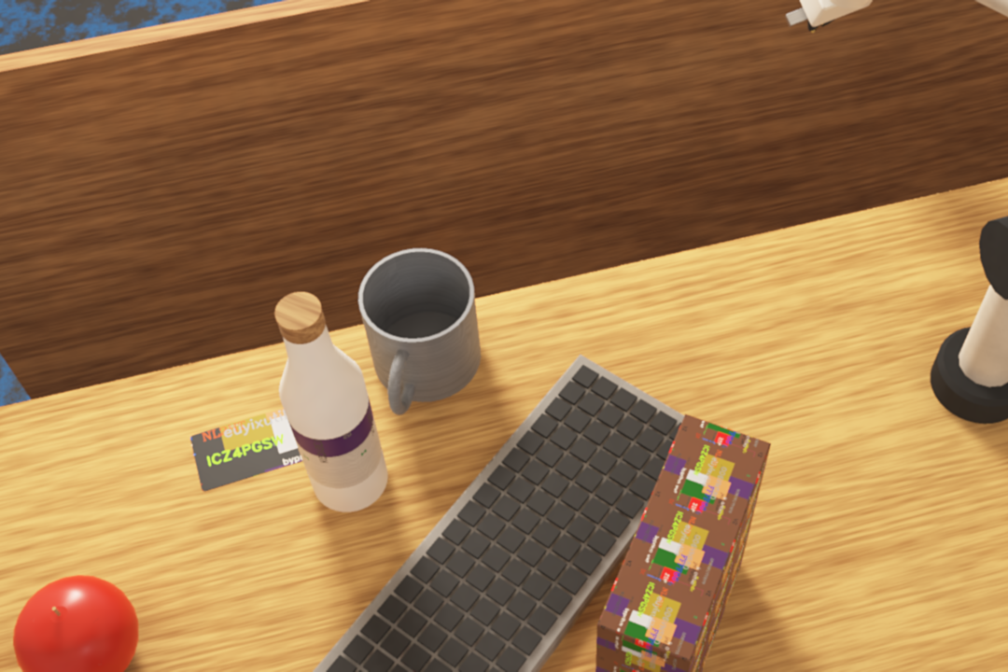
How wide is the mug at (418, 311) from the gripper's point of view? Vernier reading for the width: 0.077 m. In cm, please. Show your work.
Physical span: about 7.7 cm (your figure)
Answer: 7.7 cm
